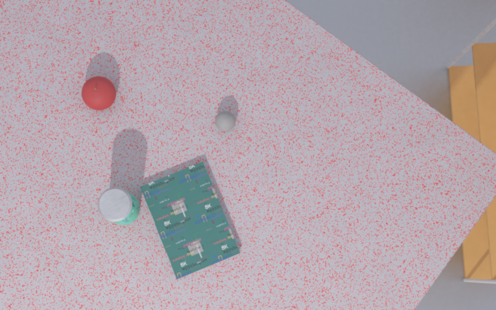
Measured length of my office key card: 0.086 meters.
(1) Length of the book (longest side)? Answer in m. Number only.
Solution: 0.2
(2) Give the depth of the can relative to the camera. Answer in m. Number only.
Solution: 1.45
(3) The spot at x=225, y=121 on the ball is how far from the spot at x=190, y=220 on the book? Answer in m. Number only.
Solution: 0.21
